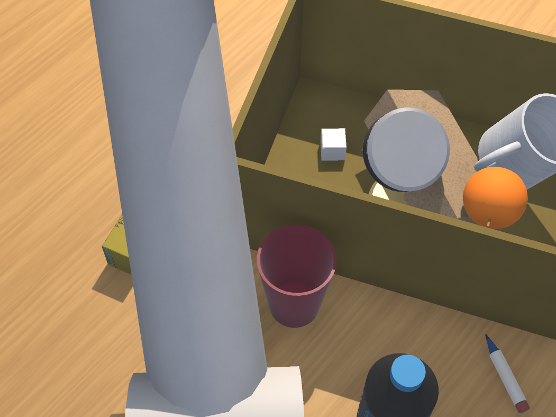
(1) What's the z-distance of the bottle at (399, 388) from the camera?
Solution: 0.793 meters.
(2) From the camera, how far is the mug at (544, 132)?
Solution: 0.985 meters.
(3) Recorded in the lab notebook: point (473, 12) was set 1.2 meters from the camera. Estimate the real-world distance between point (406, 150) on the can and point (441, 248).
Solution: 0.105 meters.
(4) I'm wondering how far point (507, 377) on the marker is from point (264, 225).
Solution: 0.298 meters.
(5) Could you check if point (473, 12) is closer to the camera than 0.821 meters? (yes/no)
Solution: No.
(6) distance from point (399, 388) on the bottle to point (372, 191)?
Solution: 0.283 meters.
